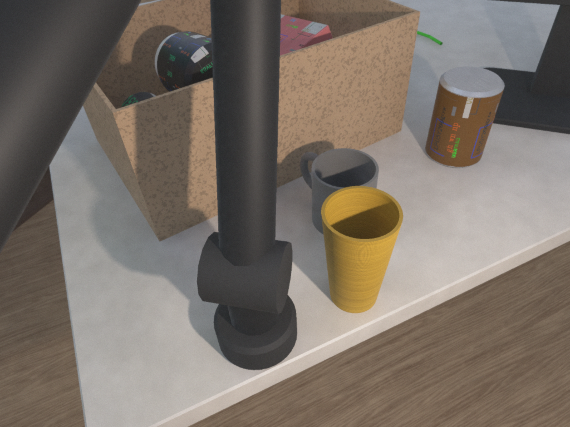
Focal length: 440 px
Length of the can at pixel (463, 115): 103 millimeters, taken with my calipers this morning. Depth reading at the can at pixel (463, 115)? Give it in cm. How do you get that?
Actual size = 10.3 cm, as given
Endpoints: (445, 165), (476, 67)
Size in the image = √((476 − 445)² + (165 − 67)²) = 103 px
Depth = focal length × actual size / size in the image = 440 × 10.3 / 103 = 44.0 cm
